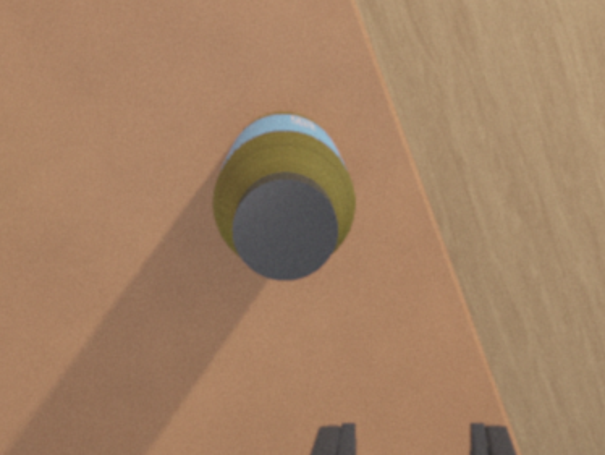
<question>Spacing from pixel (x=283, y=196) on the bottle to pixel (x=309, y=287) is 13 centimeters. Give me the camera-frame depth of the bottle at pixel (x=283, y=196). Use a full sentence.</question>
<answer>The bottle at pixel (x=283, y=196) sits 20.4 centimeters from the camera.</answer>
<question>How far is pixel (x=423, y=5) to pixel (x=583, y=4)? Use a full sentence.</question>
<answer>The vector from pixel (x=423, y=5) to pixel (x=583, y=4) has a length of 20.3 centimeters.</answer>
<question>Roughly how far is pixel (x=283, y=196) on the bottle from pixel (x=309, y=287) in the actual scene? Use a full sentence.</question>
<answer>The straight-line distance between pixel (x=283, y=196) on the bottle and pixel (x=309, y=287) is 13 centimeters.</answer>
